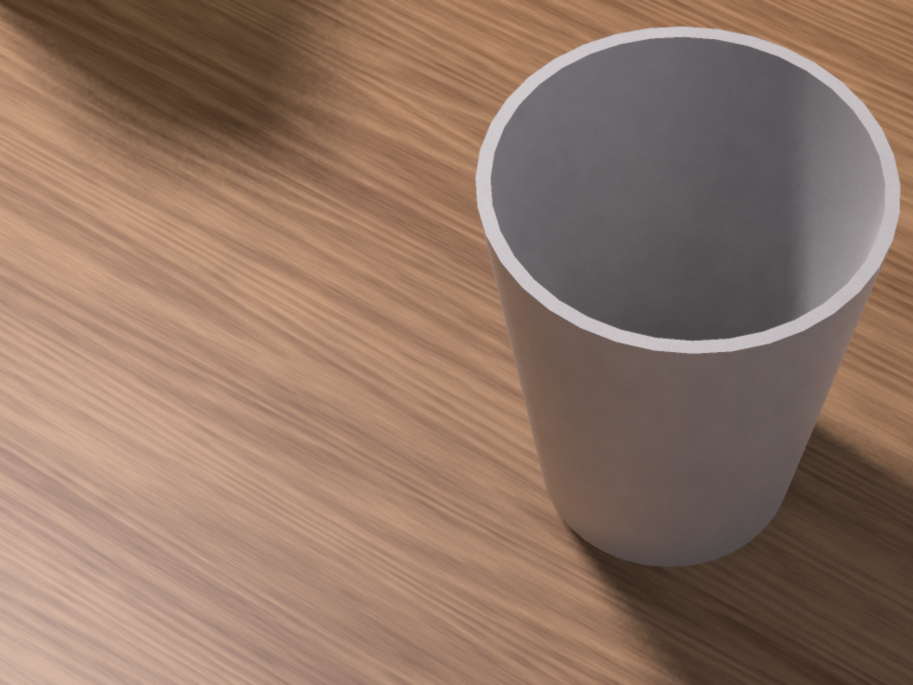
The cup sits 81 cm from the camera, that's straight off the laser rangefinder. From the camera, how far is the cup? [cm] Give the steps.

Distance from the camera: about 81.0 cm (as stated)
So the depth is 81.0 cm.
